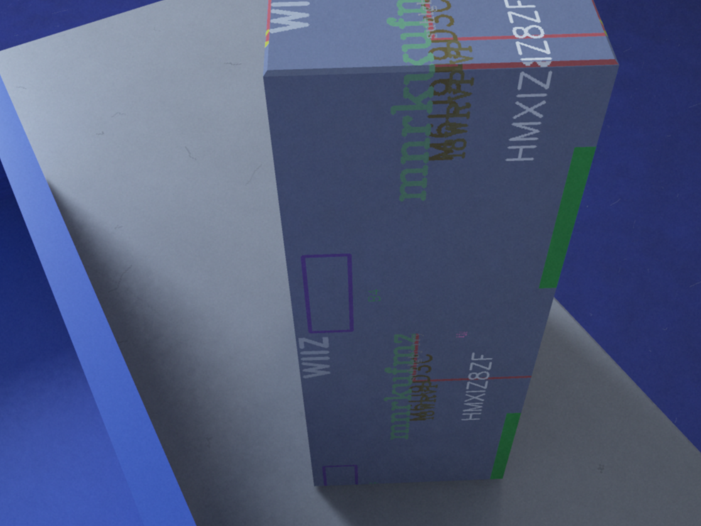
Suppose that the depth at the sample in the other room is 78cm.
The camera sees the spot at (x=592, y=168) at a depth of 141.4cm.
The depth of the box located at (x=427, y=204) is 17.1cm.
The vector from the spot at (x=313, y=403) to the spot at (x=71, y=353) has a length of 12.1cm.
